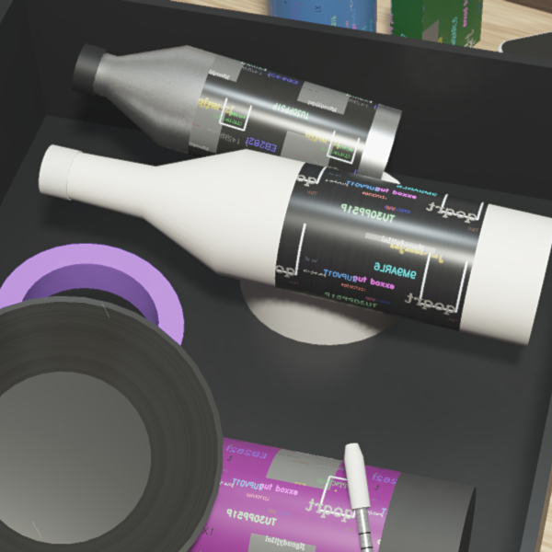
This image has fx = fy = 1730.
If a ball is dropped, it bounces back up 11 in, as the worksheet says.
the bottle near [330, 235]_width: 2.9 in
